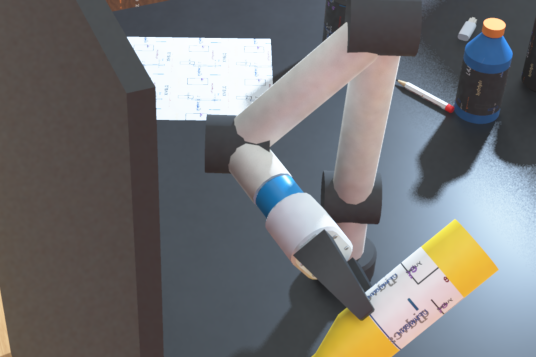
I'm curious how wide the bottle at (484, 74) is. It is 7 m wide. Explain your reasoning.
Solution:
7 m can't be right, so I'll go by the picture.
Distance ≈ 156.0 cm
Edges: (461, 65), (507, 75)
Size in pixels = sqrt((507 - 461)^2 + (75 - 65)^2) = 47 px
Focal length ≈ 1110 px
Real size = distance * size in pixels / focal length = 156.0 * 47 / 1110 = 6.6 cm
